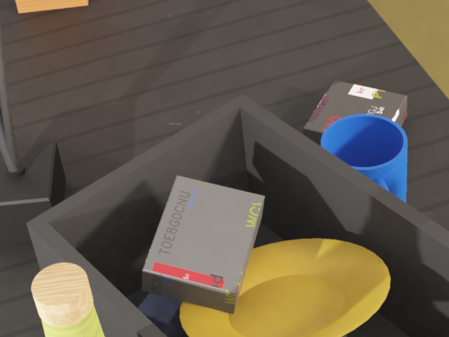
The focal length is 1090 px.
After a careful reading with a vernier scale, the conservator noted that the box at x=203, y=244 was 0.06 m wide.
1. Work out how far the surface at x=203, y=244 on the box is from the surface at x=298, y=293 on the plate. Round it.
0.07 m
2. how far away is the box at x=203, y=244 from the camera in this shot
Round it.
0.68 m
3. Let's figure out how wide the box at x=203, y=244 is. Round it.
0.06 m
